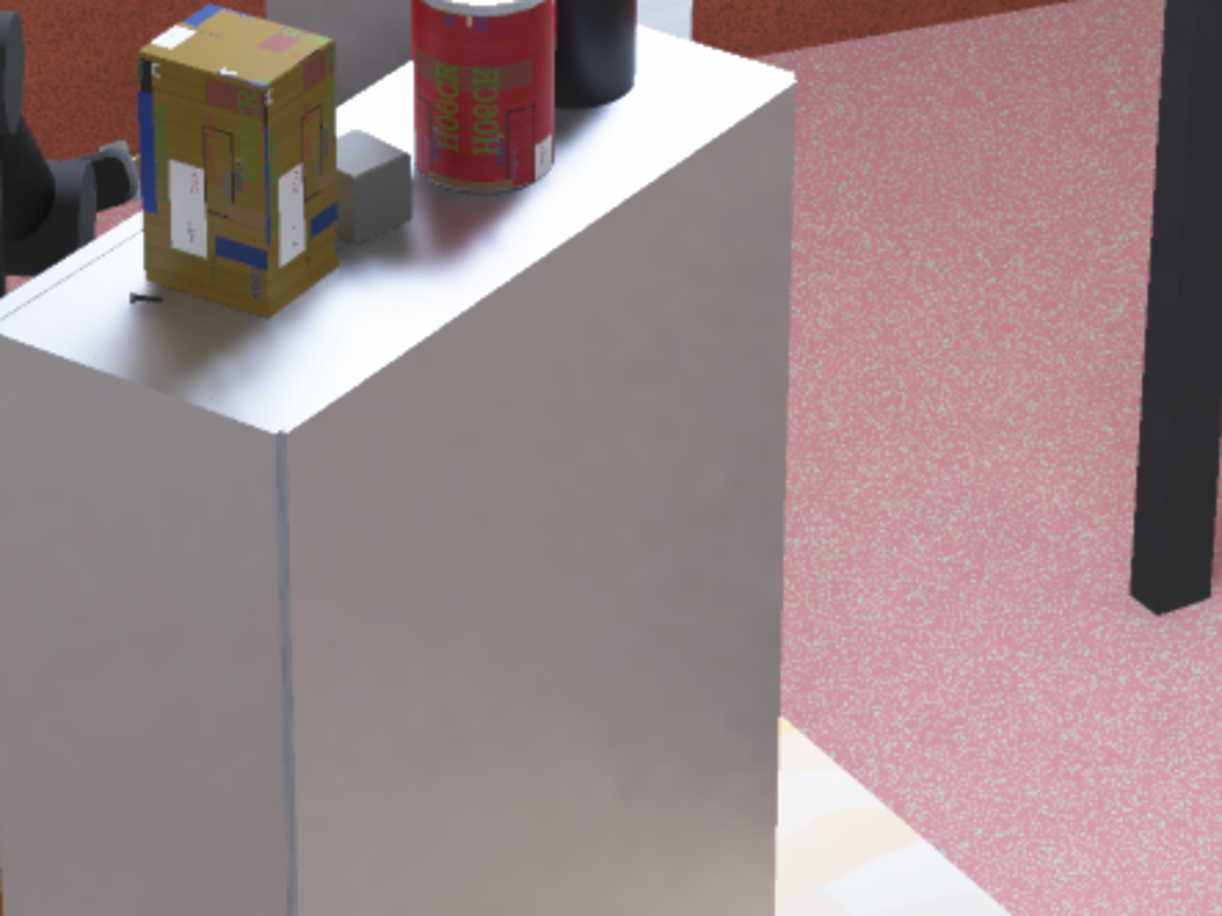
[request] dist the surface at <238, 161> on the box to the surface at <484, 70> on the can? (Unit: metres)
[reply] approximately 0.17 metres
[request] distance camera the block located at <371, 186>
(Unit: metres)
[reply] approximately 2.94 metres
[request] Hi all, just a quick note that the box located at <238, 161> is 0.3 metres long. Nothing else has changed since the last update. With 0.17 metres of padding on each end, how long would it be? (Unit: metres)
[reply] 0.64 metres
